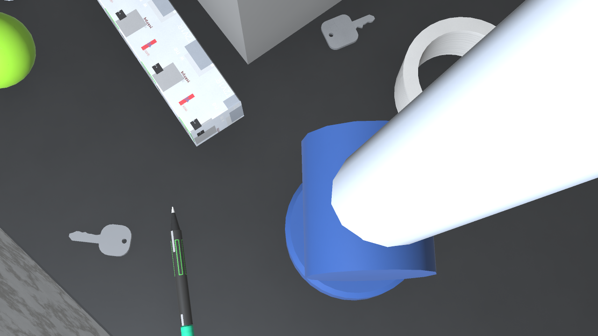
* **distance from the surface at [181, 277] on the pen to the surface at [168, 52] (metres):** 0.183
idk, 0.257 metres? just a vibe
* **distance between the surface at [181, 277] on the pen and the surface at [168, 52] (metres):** 0.183
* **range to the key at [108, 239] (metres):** 0.542
